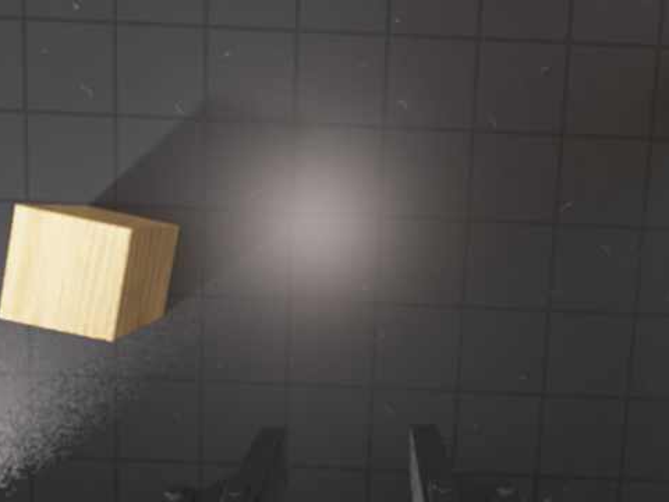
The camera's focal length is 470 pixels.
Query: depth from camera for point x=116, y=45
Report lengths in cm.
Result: 26.9
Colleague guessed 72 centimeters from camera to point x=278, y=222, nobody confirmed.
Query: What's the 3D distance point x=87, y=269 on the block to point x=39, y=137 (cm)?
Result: 10.3
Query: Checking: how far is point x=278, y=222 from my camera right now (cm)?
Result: 26.9
